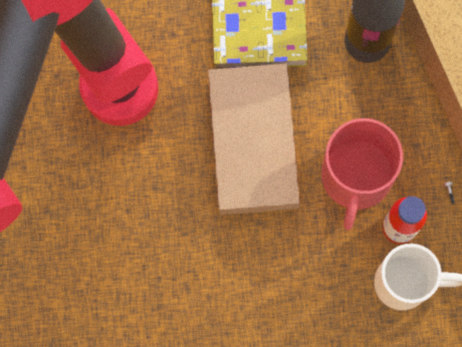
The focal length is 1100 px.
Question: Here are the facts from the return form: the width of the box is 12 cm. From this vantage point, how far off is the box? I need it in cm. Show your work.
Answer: Physical size = 12.0 cm (as stated)
Endpoints: (214, 142), (293, 136)
Size in the image = sqrt((293 - 214)**2 + (142 - 136)**2) = 79 px
Distance from the camera = focal length * physical size / size in the image = 1100 * 12.0 / 79 = 167.1 cm
